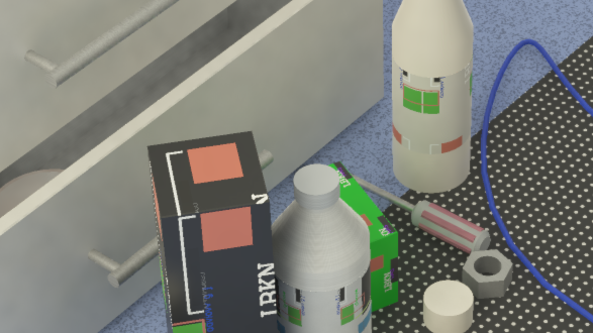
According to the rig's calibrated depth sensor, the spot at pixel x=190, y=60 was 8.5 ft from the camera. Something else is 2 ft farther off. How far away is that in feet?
10.5 ft

